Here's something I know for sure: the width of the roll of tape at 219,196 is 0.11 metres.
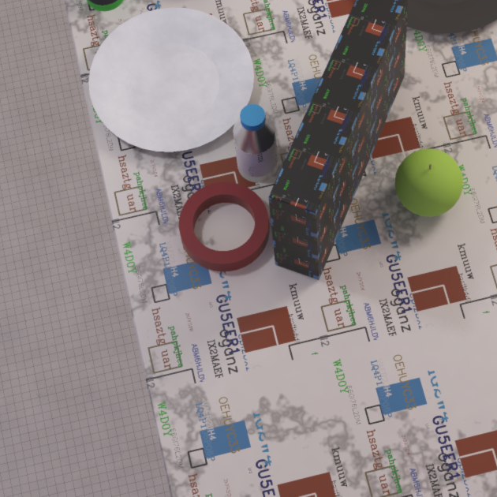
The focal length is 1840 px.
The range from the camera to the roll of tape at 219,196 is 2.27 metres.
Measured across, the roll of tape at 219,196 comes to 0.11 metres.
